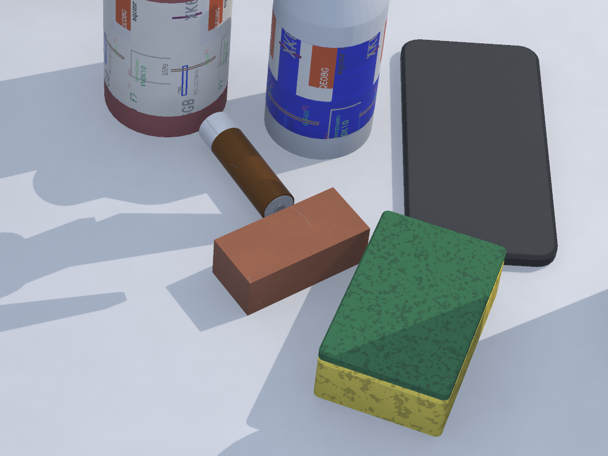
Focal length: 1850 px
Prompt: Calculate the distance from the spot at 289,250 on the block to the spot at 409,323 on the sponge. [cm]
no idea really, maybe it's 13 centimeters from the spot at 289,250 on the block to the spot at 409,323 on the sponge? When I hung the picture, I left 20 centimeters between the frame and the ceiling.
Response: 7.4

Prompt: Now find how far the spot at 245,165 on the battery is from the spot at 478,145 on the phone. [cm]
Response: 12.4

